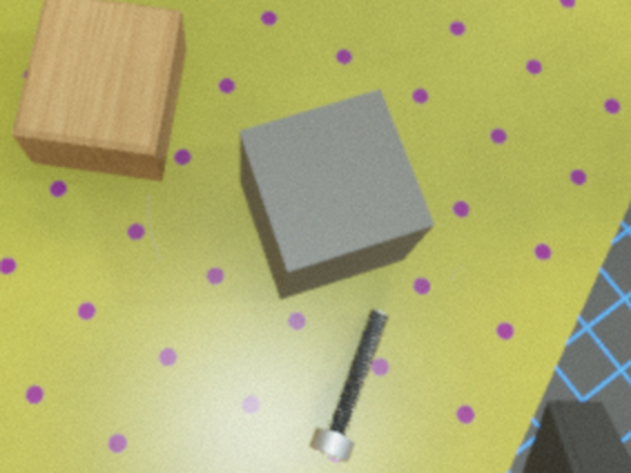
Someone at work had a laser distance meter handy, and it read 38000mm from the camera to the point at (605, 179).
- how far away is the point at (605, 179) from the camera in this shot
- It looks closer to 202mm, so I'd double-check that 38000mm.
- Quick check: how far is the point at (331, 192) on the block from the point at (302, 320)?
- 39mm
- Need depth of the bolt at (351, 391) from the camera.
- About 176mm from the camera.
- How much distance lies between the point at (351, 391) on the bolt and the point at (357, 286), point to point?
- Somewhere around 26mm.
